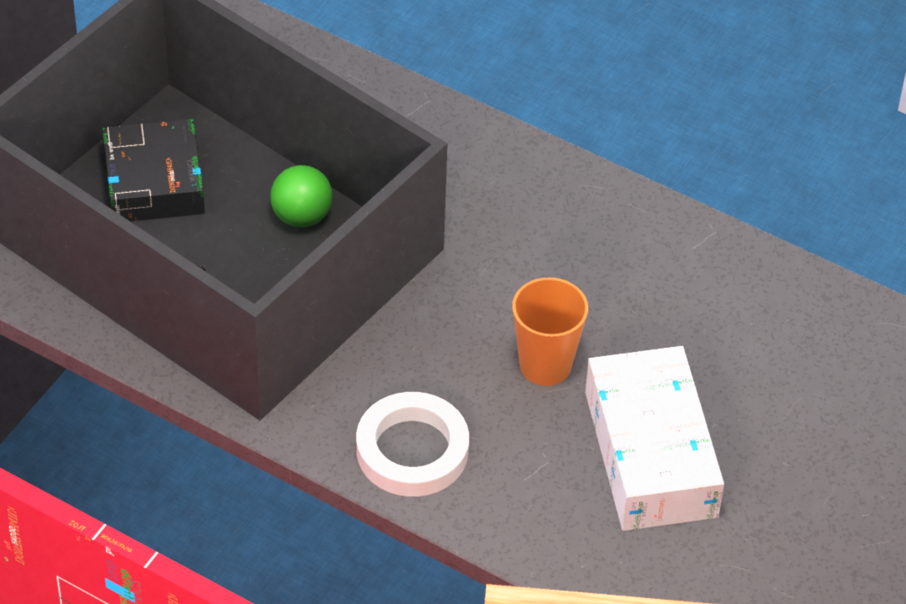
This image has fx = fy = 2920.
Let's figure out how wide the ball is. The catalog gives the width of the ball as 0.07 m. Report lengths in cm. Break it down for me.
Real span = 7.0 cm (from the question)
Answer: 7.0 cm
